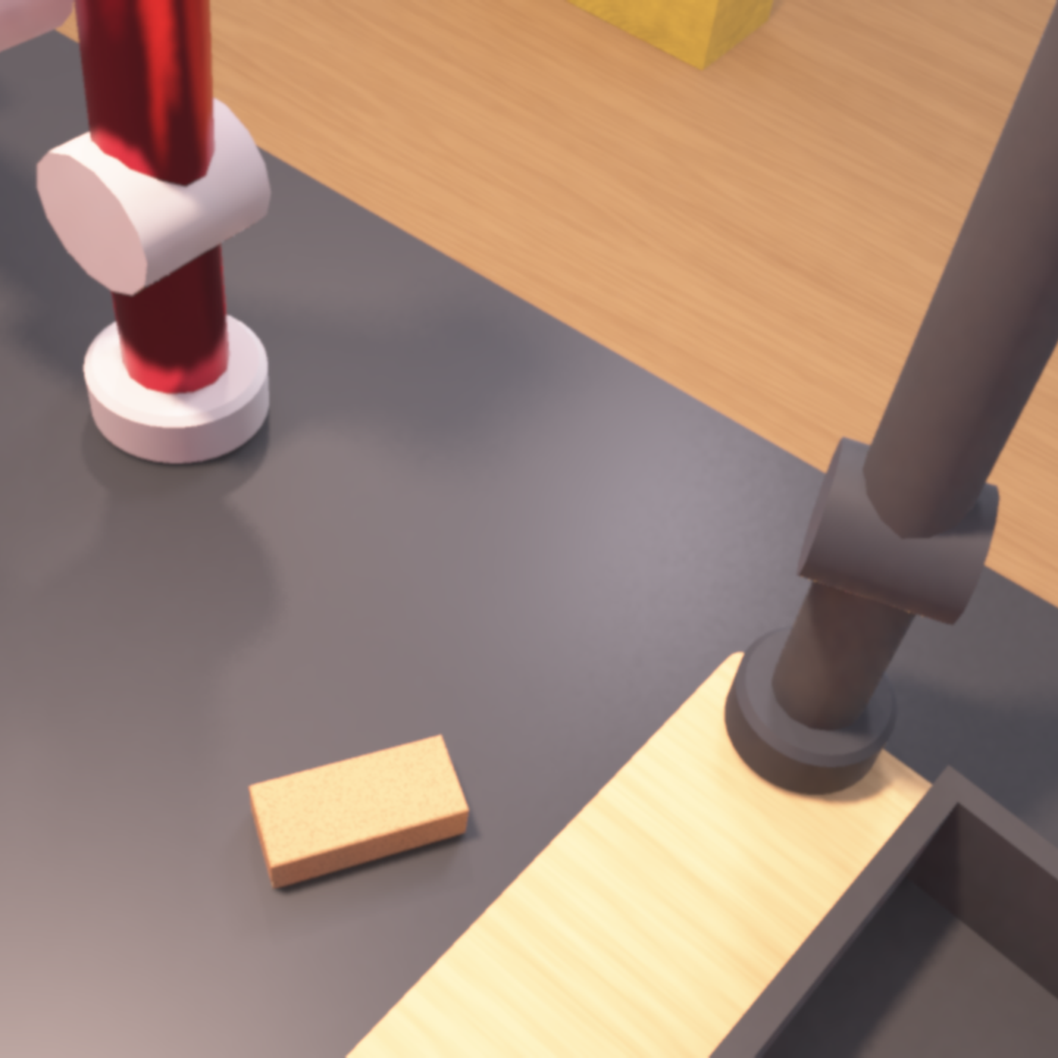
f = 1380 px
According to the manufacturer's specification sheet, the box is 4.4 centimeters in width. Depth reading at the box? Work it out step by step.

Physical size: about 4.4 cm (given)
Edges: (345, 762), (373, 859)
Apparent size = sqrt((373 - 345)^2 + (859 - 762)^2) = 101 px
Depth = focal length * physical size / apparent size = 1380 * 4.4 / 101 = 60.1 cm
